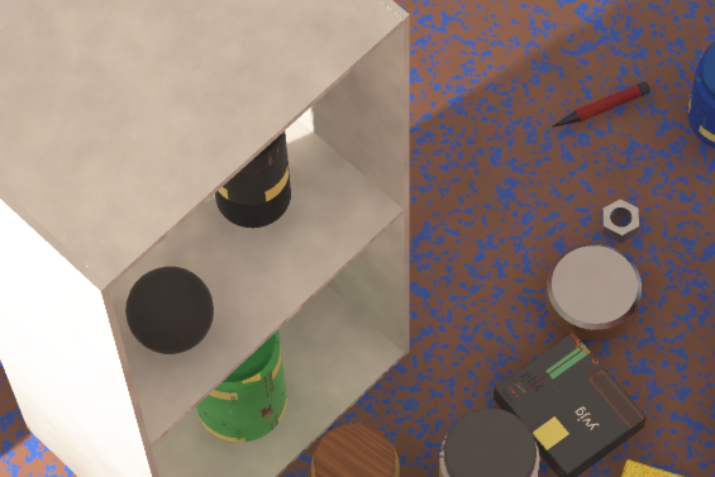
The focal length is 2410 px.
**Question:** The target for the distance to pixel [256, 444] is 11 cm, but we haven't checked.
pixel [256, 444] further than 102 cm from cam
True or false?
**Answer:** True.

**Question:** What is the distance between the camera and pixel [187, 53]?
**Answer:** 163 cm.

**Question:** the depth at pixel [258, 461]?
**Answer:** 211 cm.

